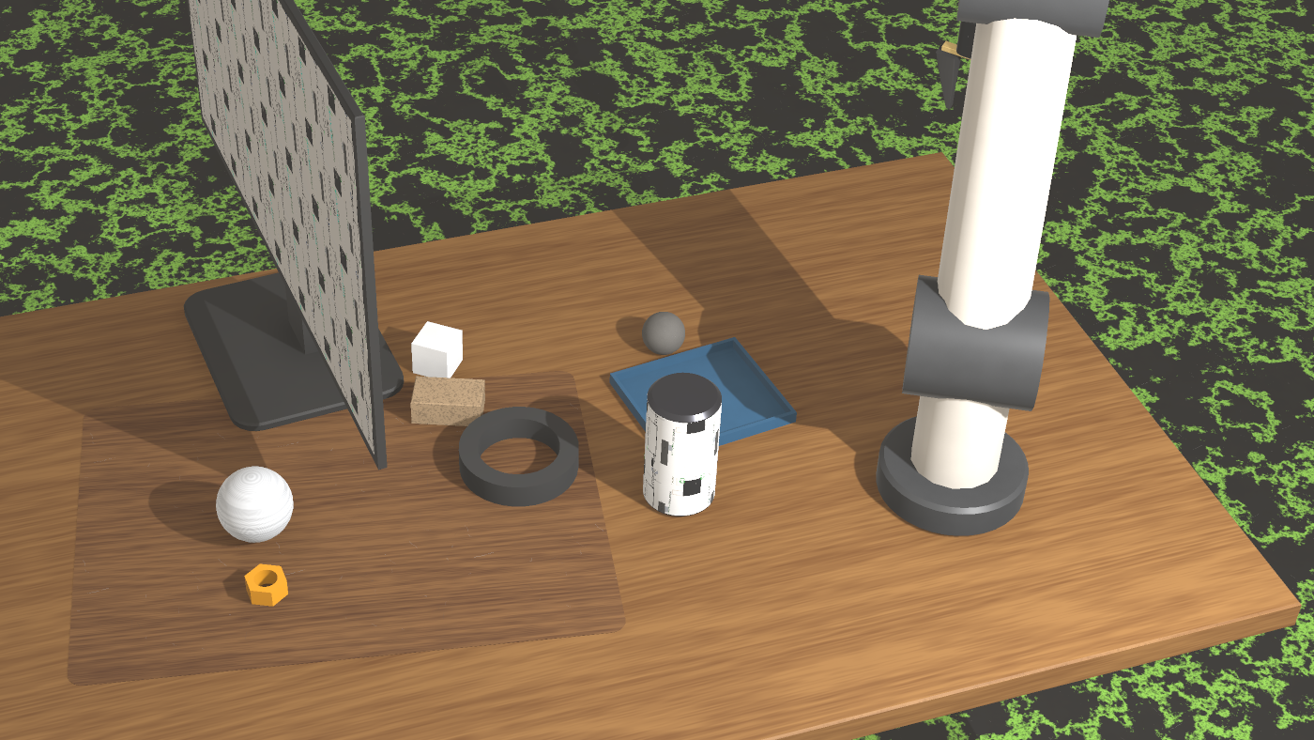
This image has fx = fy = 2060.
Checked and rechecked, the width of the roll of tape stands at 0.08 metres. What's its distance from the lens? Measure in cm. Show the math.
True span ≈ 8.0 cm (as stated)
Endpoints: (459, 456), (578, 456)
Span in the image = 578 - 459 = 119 px
Distance = focal length · true span / span in the image = 2060 · 8.0 / 119 = 138.5 cm
